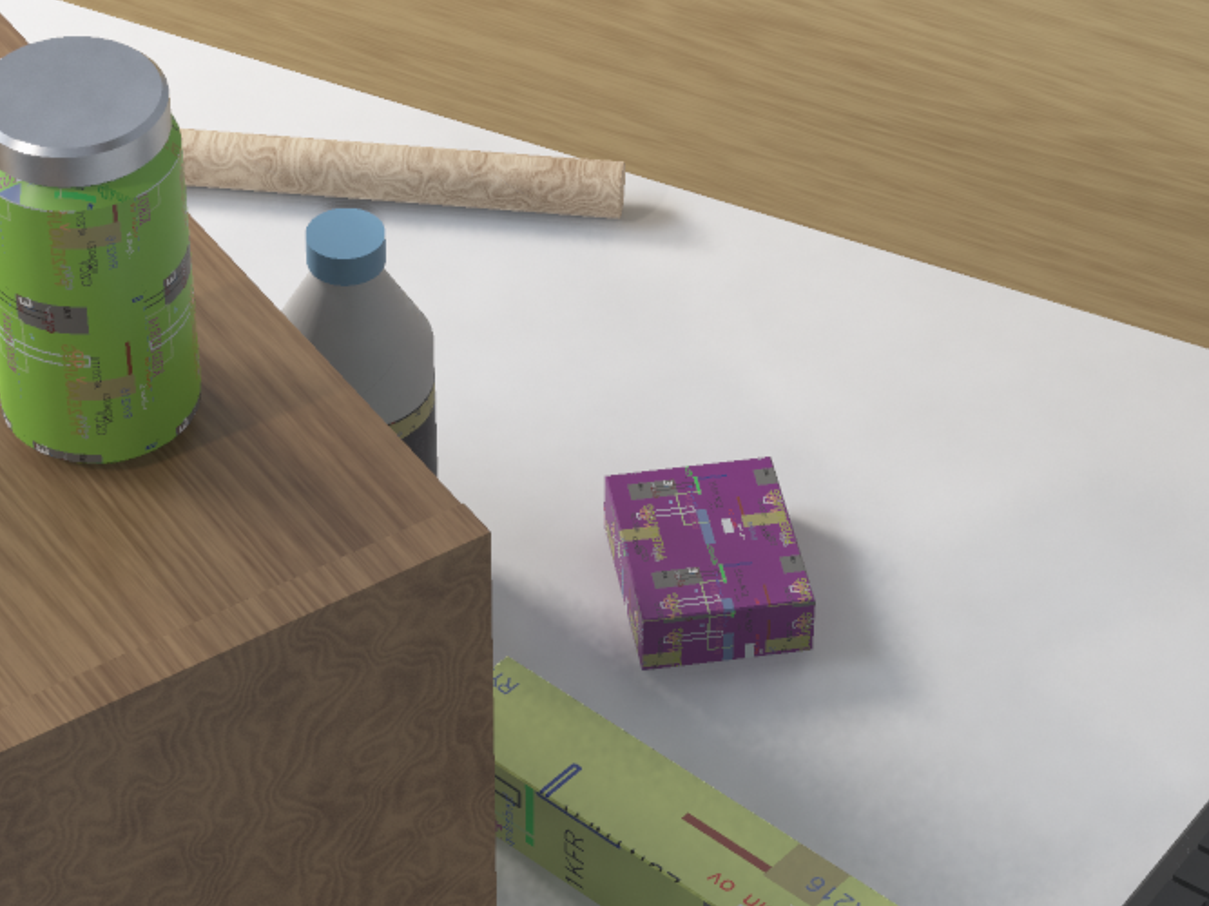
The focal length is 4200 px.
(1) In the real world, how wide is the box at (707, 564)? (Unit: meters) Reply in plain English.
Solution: My estimate is 0.07 meters.
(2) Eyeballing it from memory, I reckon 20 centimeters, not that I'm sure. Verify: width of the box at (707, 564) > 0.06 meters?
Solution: yes
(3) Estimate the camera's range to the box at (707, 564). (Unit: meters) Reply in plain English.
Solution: Somewhere near 1.65 meters.
